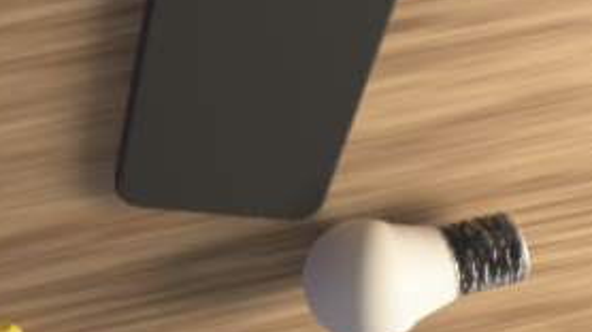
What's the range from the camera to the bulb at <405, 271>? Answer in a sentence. I'd estimate 0.268 m.
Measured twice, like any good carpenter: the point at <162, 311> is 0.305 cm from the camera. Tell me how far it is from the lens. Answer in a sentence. I think there's been a mix-up: it looks like 0.305 m, not 0.305 cm.
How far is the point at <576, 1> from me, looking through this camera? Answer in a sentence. The point at <576, 1> sits about 0.259 m away.
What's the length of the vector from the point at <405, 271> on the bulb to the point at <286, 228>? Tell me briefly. 0.048 m
